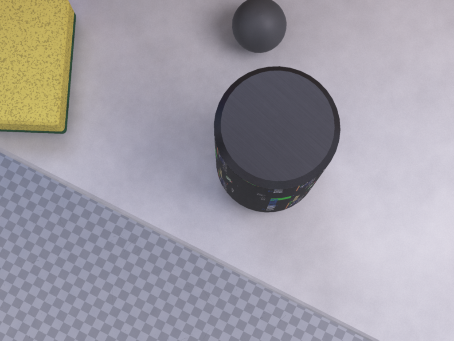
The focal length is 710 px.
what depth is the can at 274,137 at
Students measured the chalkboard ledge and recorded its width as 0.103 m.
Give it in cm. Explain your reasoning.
True size ~ 7.3 cm
Edges: (214, 142), (339, 135)
Size in the image = sqrt((339 - 214)**2 + (142 - 135)**2) = 125 px
Distance from the camera = focal length * true size / size in the image = 710 * 7.3 / 125 = 41.5 cm
